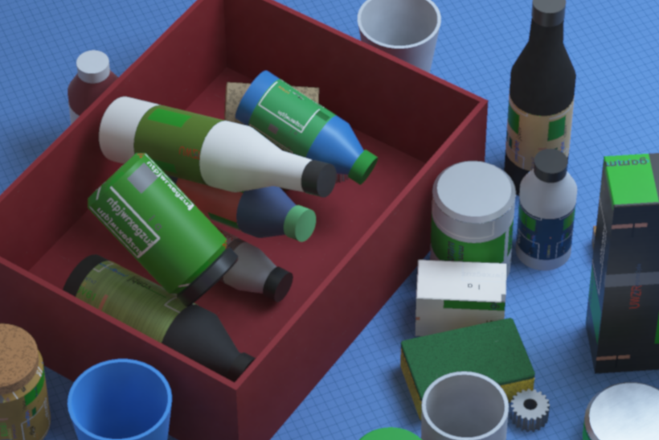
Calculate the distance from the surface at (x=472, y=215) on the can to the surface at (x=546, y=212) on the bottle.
roughly 0.08 m

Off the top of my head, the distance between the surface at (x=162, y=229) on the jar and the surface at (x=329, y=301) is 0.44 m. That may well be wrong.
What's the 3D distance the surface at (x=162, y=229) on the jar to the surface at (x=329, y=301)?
roughly 0.16 m

